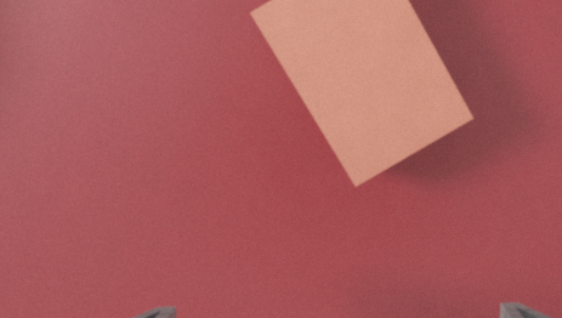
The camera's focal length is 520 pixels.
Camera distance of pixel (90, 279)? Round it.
17 cm
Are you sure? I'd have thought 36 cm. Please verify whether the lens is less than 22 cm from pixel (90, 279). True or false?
true
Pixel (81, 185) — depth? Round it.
17 cm
